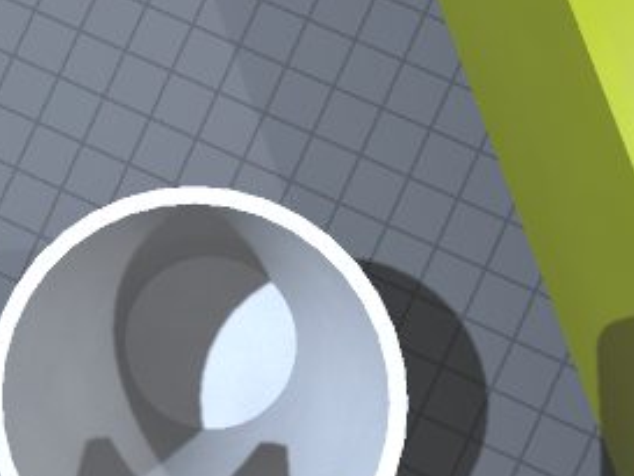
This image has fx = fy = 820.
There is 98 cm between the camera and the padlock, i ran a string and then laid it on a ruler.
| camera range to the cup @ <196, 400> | 21.5 cm |
